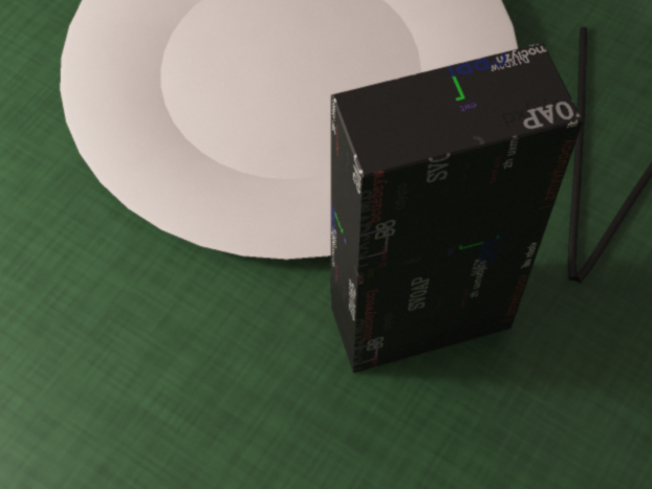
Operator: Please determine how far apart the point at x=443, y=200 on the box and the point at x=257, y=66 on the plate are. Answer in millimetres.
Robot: 255 mm
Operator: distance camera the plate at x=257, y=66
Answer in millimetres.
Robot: 654 mm
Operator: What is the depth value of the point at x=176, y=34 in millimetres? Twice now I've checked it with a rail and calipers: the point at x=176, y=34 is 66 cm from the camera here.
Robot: 660 mm
